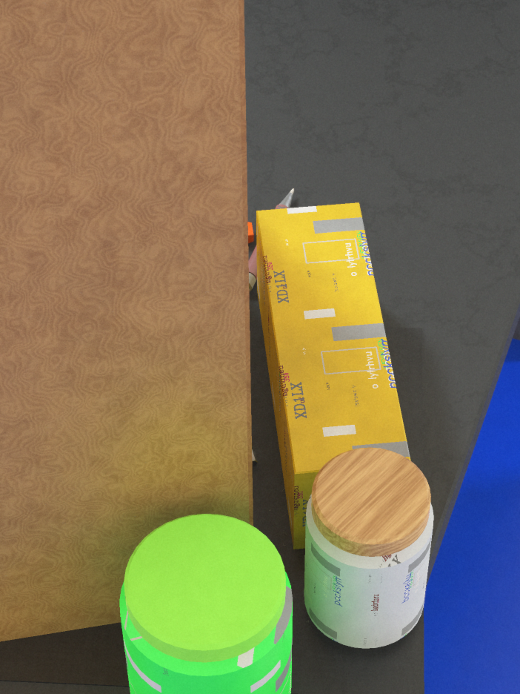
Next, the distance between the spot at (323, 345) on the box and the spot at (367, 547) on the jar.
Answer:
160 millimeters
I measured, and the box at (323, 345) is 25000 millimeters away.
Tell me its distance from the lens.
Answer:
About 1003 millimeters, going by the photo. Is 25000 millimeters a typo?
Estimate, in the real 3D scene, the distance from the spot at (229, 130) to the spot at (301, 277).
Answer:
334 millimeters
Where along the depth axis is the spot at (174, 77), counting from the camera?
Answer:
682 millimeters
